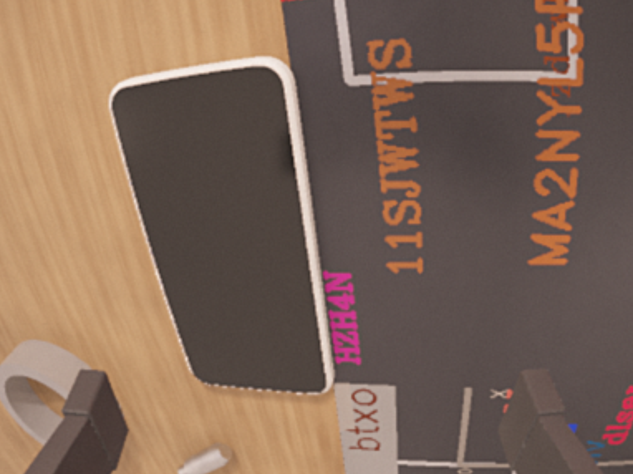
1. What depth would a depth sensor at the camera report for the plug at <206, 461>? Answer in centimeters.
Roughly 27.8 centimetres
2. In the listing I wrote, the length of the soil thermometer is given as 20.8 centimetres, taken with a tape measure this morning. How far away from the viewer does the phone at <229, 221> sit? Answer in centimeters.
Roughly 19.7 centimetres
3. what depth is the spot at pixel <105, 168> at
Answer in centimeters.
Roughly 20.7 centimetres
